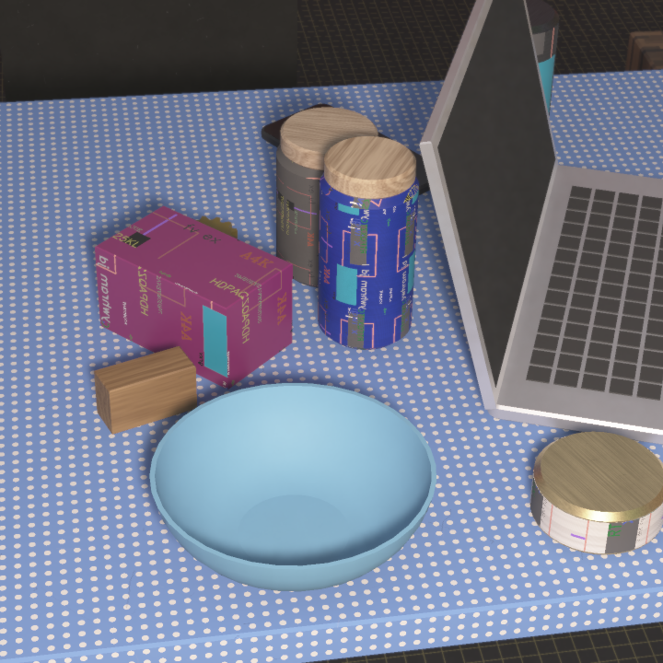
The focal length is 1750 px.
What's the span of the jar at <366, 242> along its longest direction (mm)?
149 mm.
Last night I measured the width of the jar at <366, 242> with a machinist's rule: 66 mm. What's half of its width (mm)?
33 mm.
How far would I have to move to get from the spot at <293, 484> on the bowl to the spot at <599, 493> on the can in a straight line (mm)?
194 mm.
